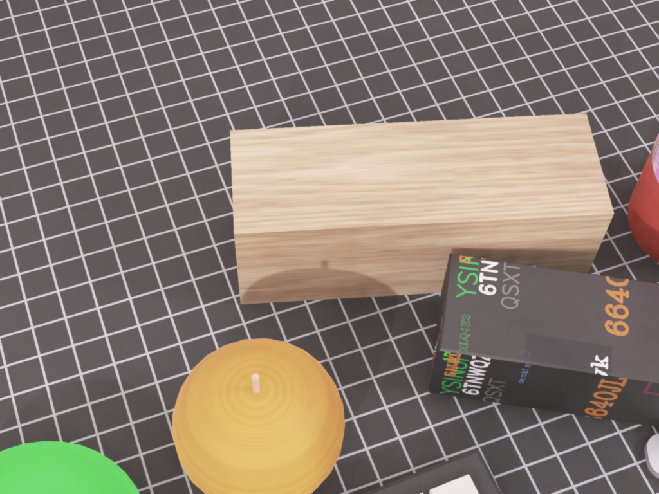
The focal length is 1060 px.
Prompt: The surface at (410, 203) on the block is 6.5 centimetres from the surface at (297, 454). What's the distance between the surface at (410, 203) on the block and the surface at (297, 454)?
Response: 6.5 centimetres.

